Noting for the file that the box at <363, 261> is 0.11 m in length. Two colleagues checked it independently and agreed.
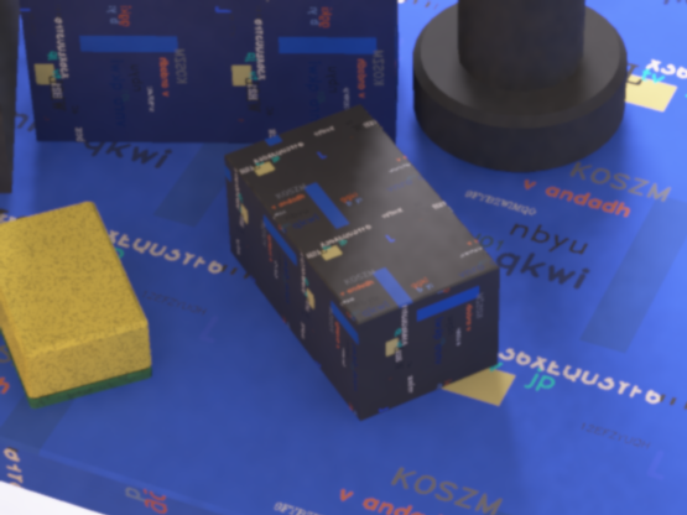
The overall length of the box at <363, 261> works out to 0.11 m.
